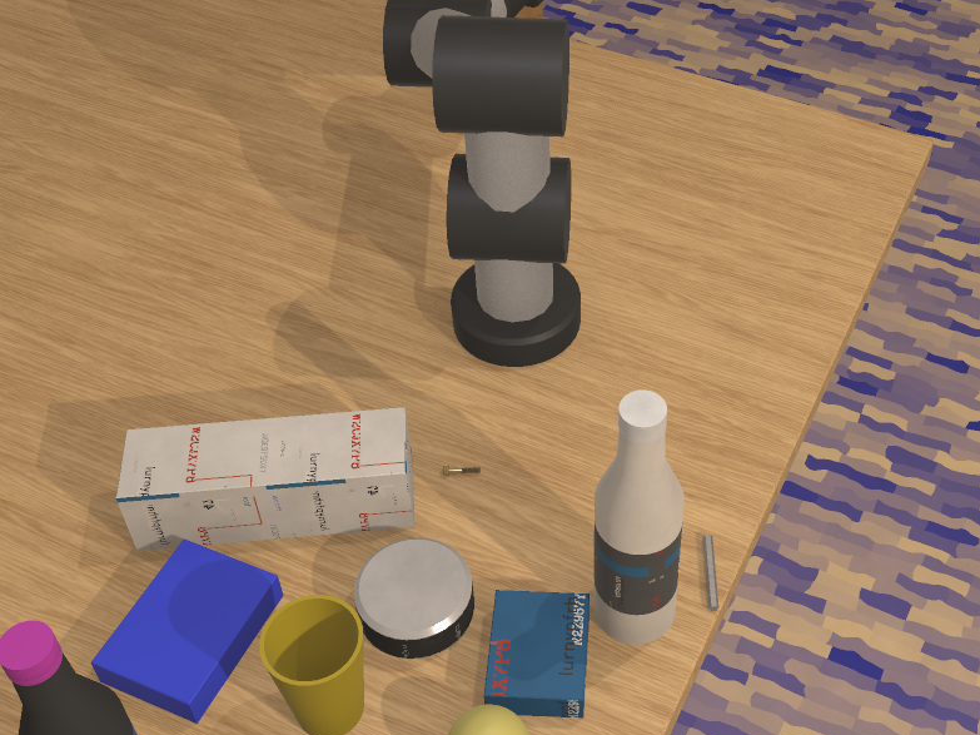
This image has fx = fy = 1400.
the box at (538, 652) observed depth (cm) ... 97.9
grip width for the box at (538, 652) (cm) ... 6.8
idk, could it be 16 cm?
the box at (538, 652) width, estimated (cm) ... 6.8
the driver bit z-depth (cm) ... 104.9
